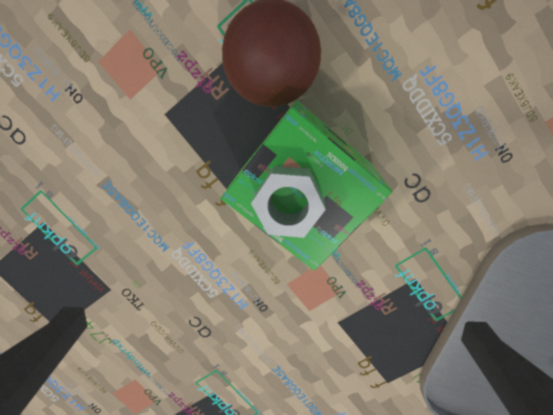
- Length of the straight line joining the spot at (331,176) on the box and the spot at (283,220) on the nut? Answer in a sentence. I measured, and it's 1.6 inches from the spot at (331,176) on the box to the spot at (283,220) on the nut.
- The segment joining the spot at (331,176) on the box and the spot at (283,220) on the nut has a length of 1.6 inches.
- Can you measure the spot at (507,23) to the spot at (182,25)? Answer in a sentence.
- The distance from the spot at (507,23) to the spot at (182,25) is 9.5 inches.
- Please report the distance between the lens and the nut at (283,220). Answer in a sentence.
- The z-distance from the camera to the nut at (283,220) is 8.9 inches.
